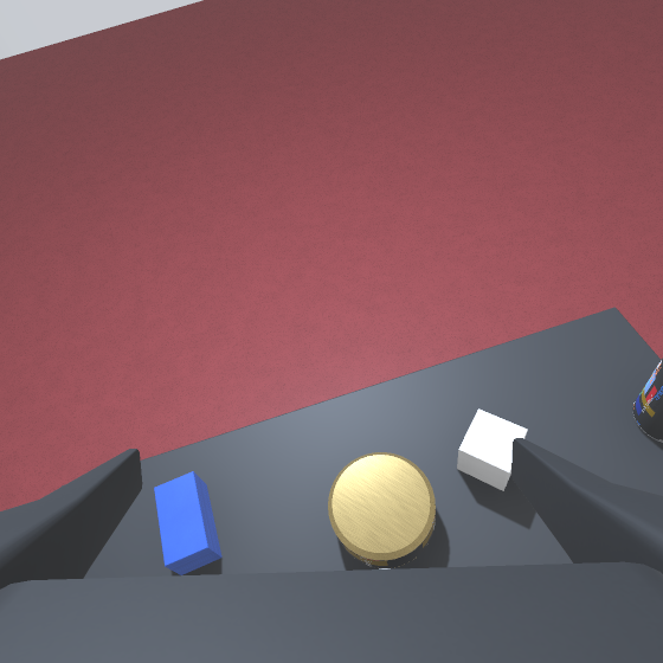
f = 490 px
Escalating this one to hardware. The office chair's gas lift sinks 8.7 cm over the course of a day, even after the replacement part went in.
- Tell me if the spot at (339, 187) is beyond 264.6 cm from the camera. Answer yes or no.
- No
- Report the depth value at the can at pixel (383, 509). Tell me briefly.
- Its depth is about 38.3 cm.
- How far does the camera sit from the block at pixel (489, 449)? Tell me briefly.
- 39.2 cm or so.
